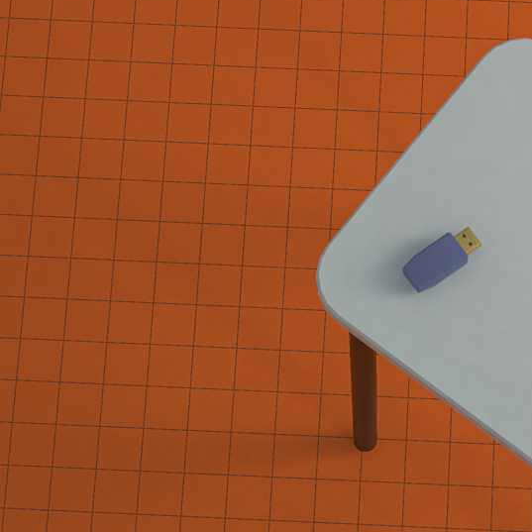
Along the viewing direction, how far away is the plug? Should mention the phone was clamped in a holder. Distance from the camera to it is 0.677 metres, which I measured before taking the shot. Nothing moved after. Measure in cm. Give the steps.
Distance from the camera ≈ 67.7 cm (as stated)
No estimate is needed, so the answer is 67.7 cm.
